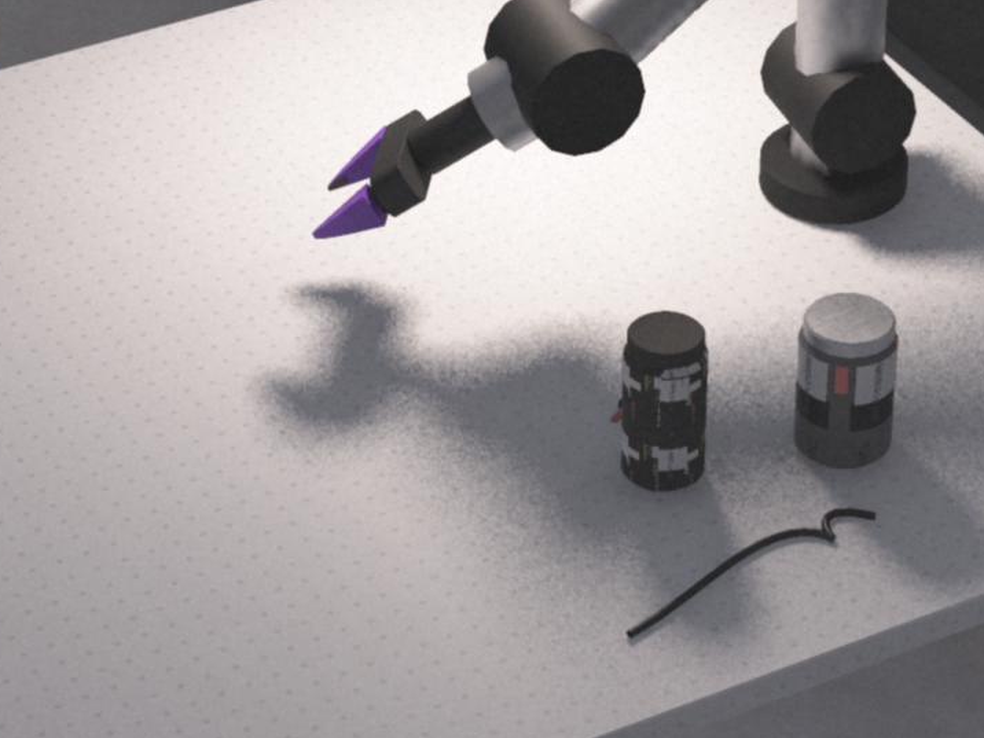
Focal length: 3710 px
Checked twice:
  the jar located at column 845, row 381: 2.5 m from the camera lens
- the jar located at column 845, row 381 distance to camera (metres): 2.5
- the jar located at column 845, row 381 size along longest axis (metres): 0.12
